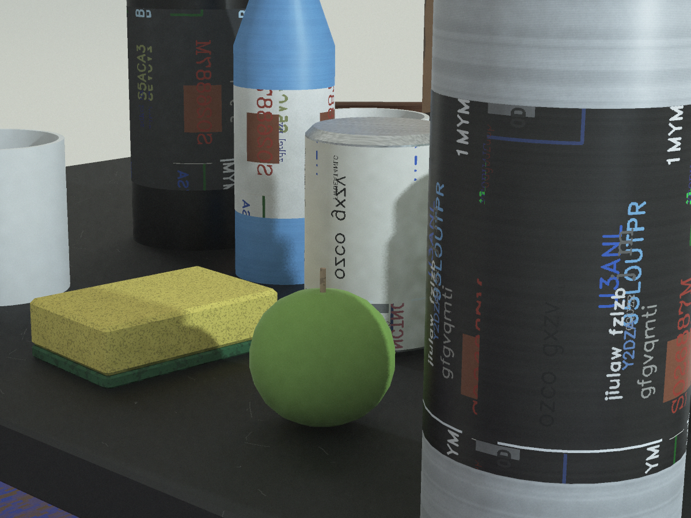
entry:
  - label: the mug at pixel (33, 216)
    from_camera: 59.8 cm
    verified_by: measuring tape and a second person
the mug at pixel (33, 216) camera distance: 59.8 cm
